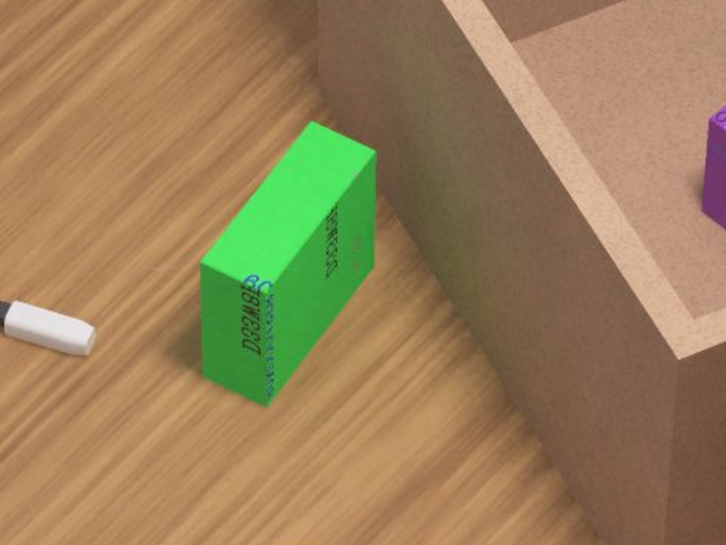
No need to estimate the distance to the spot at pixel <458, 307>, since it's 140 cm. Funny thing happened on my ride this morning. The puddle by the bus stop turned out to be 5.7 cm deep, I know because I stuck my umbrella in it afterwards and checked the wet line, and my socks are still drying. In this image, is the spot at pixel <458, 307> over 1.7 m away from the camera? No
